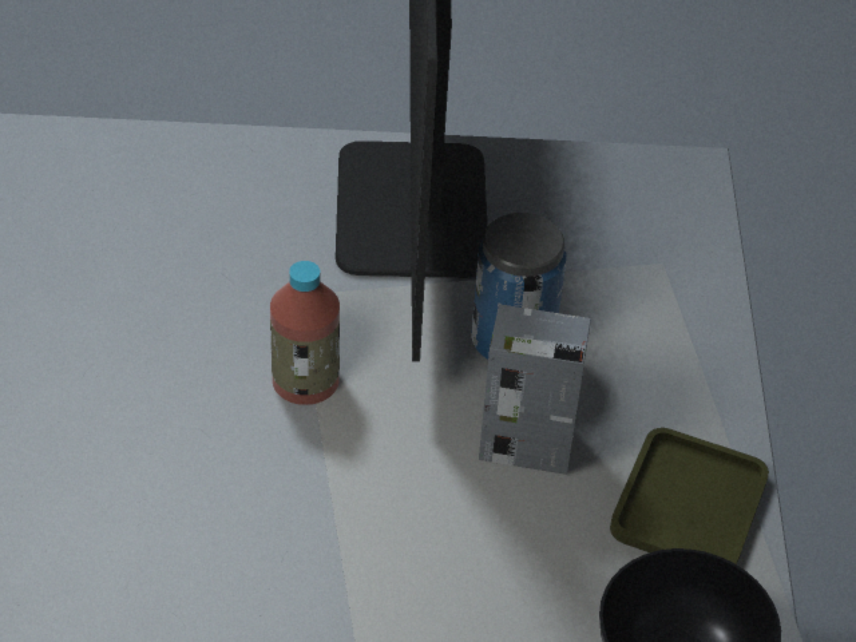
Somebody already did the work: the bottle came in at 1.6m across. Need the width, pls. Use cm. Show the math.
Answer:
1.6m can't be right, so I'll go by the picture.
Distance from the camera ≈ 176.5 cm
Edge pixels: (270, 333), (339, 333)
Span in pixels = 339 − 270 = 69 px
Focal length ≈ 1790 px
Actual span = distance from the camera × span in pixels ÷ focal length = 176.5 × 69 ÷ 1790 = 6.8 cm
